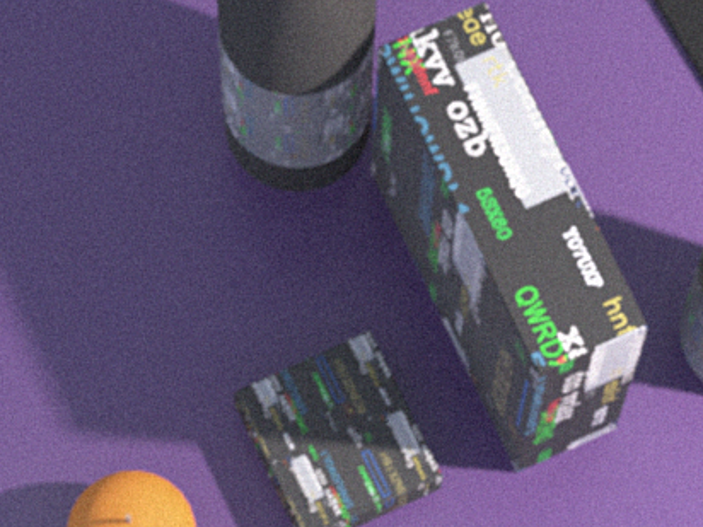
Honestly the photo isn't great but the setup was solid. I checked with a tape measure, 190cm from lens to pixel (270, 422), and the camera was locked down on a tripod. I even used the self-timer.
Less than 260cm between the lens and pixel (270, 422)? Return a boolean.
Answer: True
